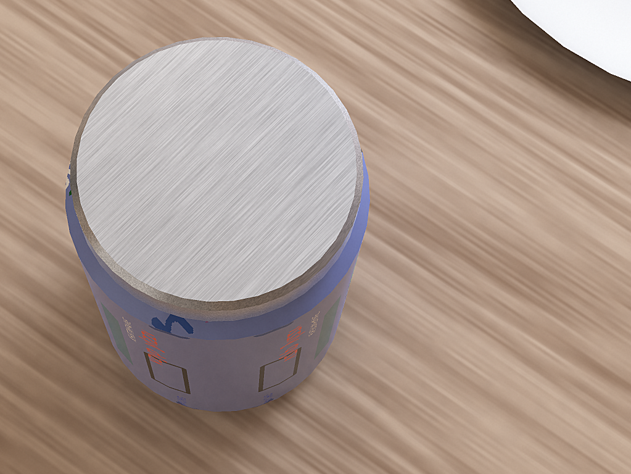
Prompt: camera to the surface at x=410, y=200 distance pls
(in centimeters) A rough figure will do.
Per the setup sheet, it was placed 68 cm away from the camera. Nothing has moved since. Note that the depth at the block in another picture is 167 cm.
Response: 68

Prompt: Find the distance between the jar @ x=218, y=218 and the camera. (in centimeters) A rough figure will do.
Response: 48

